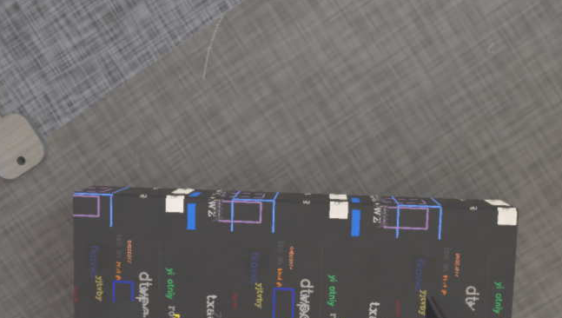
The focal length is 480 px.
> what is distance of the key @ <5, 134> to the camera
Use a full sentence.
Measured from the camera, the key @ <5, 134> is 0.214 metres away.
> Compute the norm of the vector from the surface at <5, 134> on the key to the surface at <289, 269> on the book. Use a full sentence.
Going straight from the surface at <5, 134> on the key to the surface at <289, 269> on the book covers 0.136 metres.
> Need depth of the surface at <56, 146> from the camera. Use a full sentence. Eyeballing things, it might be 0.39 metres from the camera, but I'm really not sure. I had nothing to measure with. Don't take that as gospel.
The range from the camera to the surface at <56, 146> is 0.217 metres.
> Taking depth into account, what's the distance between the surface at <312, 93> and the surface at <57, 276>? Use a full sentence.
As the crow flies, the surface at <312, 93> to the surface at <57, 276> is 0.141 metres.
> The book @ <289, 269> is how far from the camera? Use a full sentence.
Along the camera's viewing axis, the book @ <289, 269> is 0.195 metres out.
